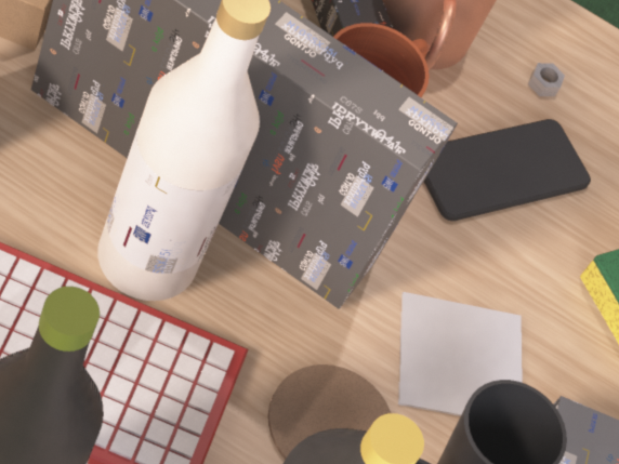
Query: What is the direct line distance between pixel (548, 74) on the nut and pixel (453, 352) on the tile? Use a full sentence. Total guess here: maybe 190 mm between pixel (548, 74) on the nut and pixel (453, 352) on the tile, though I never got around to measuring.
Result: A string stretched from pixel (548, 74) on the nut to pixel (453, 352) on the tile would measure 304 mm.
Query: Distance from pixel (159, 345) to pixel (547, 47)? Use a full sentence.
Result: From pixel (547, 47) to pixel (159, 345) it is 491 mm.
